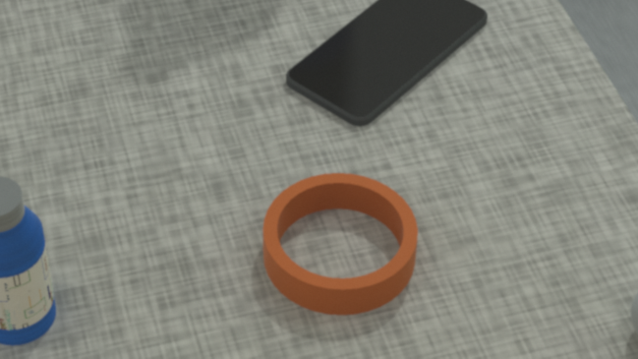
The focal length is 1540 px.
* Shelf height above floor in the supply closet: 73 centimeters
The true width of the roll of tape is 9 centimeters.
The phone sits 106 centimeters from the camera.
